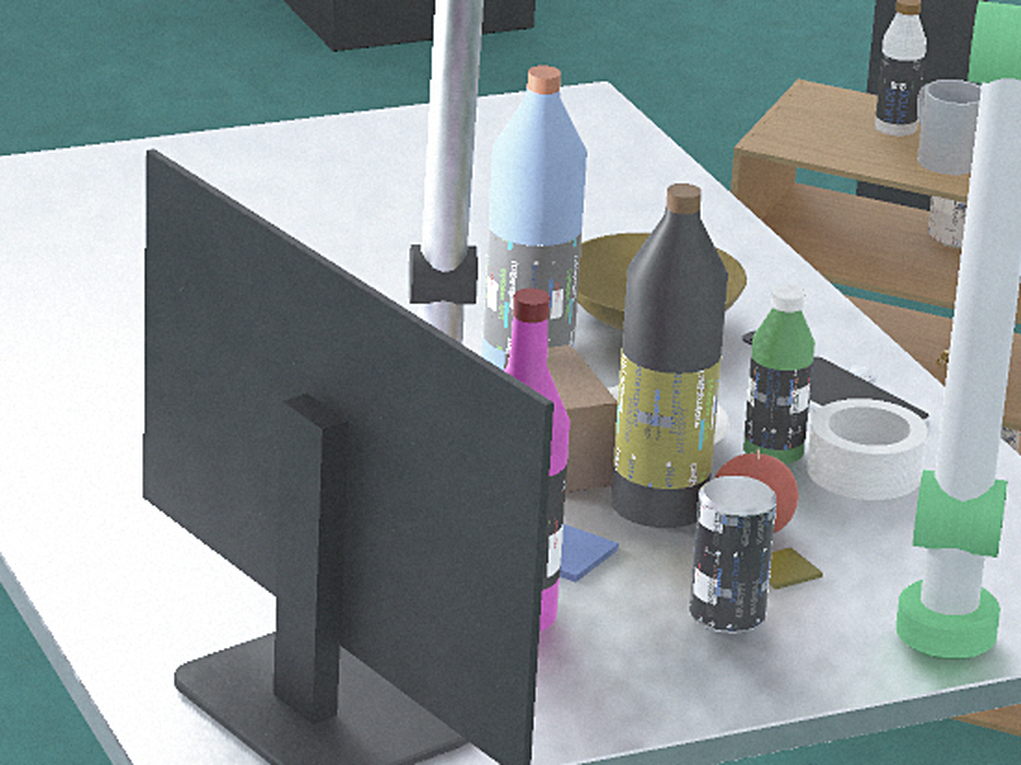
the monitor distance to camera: 3.12 m
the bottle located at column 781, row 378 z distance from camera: 3.61 m
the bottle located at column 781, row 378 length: 0.16 m
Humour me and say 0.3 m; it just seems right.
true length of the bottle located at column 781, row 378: 0.16 m
